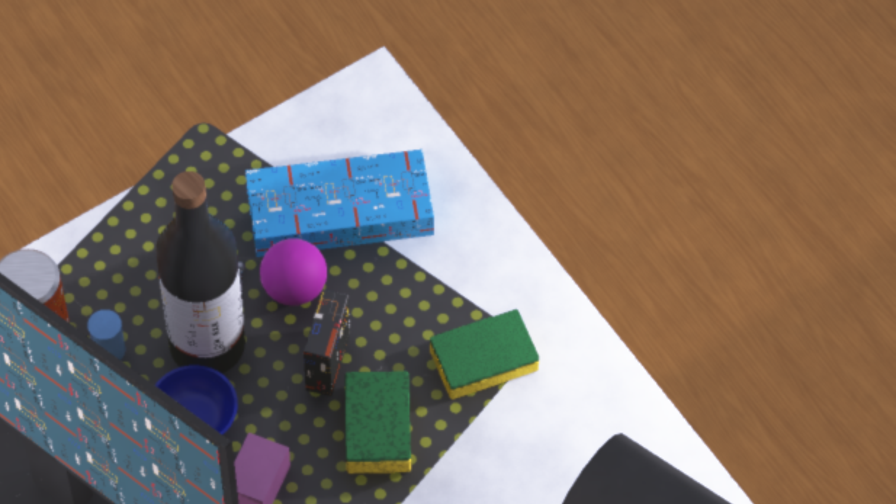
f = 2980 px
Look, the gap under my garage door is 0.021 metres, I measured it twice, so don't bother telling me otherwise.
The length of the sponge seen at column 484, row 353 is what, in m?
0.1 metres

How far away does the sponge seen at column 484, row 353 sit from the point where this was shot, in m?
2.93 metres

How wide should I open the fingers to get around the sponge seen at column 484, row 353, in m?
0.07 metres

